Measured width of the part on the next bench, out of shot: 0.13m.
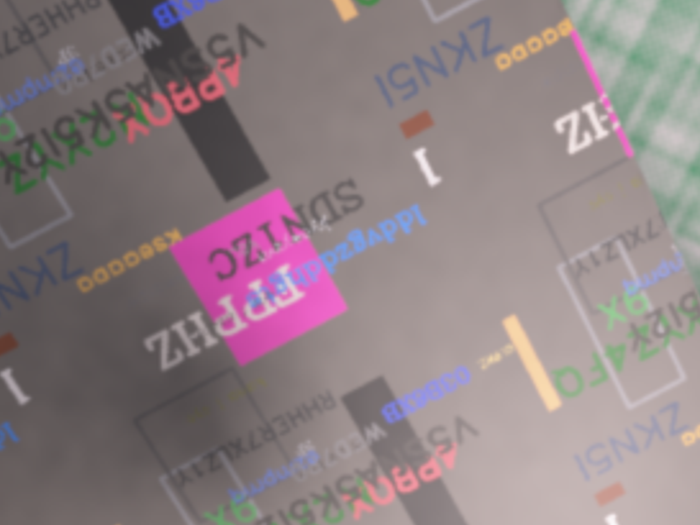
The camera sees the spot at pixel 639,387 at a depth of 0.159m.
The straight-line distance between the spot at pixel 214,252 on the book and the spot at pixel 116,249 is 0.013m.
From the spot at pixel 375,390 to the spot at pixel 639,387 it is 0.039m.
